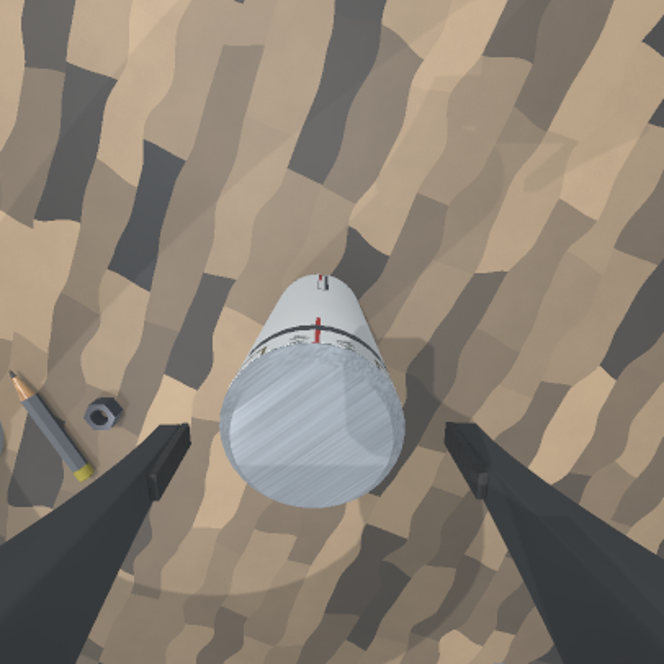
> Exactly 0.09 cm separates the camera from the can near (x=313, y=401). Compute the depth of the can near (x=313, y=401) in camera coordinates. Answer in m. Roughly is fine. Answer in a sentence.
0.09 cm can't be right. It looks like about 0.09 meters.
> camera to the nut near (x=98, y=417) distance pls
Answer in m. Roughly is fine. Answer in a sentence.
The depth is 0.24 meters.
